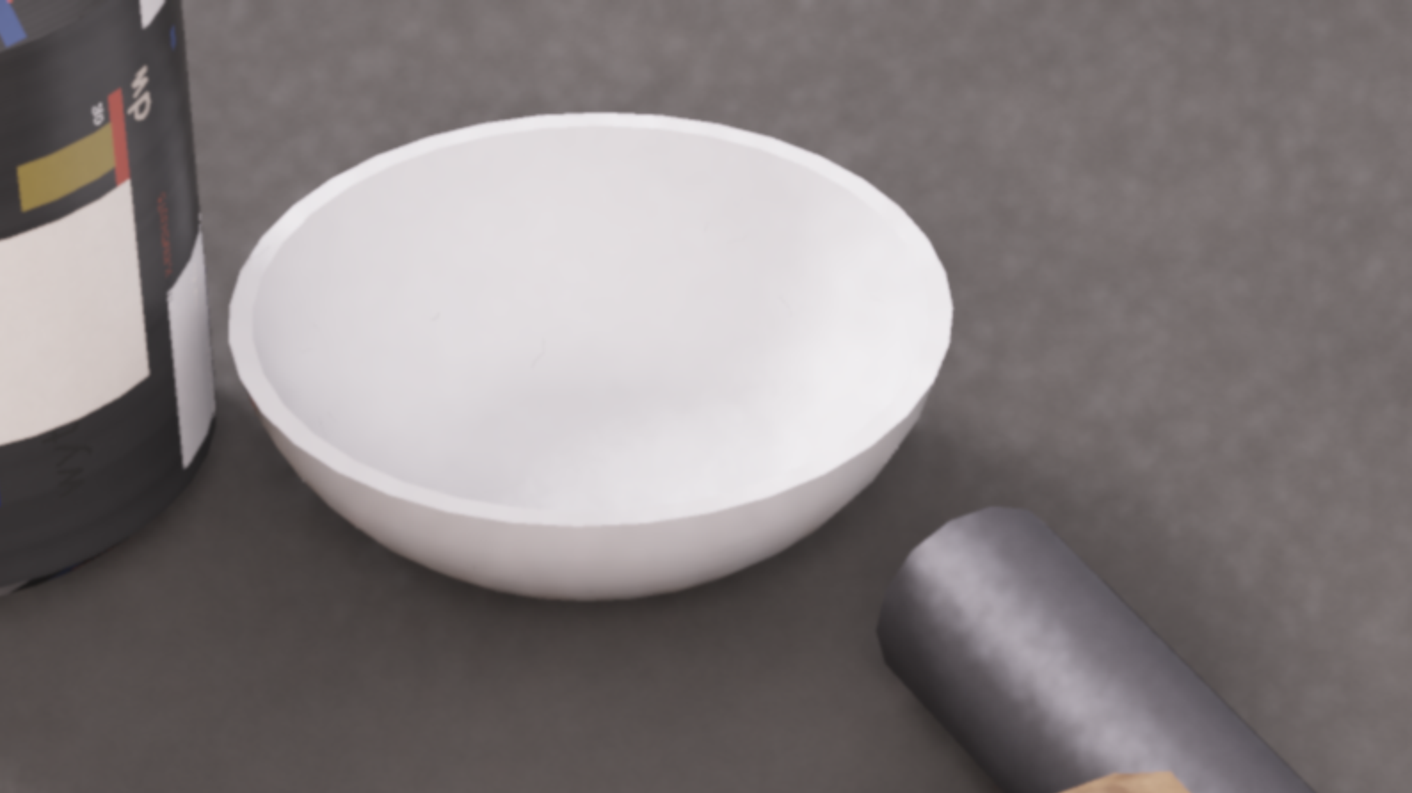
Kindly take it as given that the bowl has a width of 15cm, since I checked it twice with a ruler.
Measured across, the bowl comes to 15cm.
